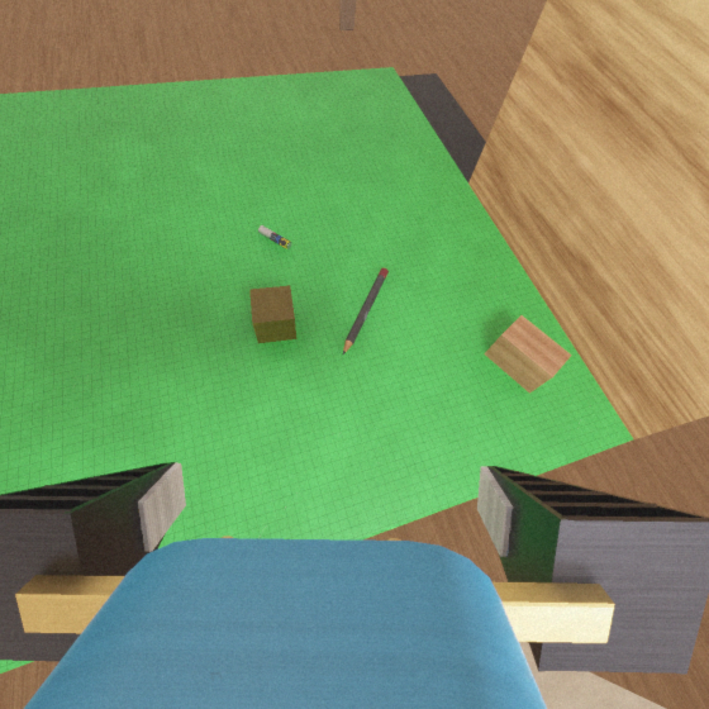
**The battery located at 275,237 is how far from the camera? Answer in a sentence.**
In camera coordinates, the battery located at 275,237 has a depth of 44.6cm.

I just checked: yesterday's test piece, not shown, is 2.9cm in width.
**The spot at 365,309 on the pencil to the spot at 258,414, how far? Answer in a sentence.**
The segment joining the spot at 365,309 on the pencil and the spot at 258,414 has a length of 16cm.

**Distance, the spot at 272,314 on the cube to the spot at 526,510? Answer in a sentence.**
From the spot at 272,314 on the cube to the spot at 526,510 it is 30.4cm.

